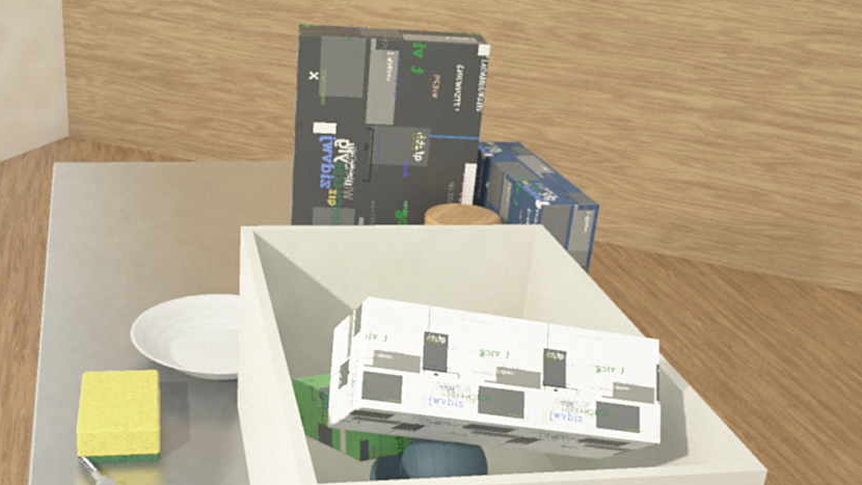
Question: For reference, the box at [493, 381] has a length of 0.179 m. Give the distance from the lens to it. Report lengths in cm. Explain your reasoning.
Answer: True size = 17.9 cm (your figure)
Edges: (332, 360), (659, 398)
Apparent size = sqrt((659 - 332)**2 + (398 - 360)**2) = 329 px
Focal length ~ 1080 px
Depth = focal length * true size / apparent size = 1080 * 17.9 / 329 = 58.8 cm
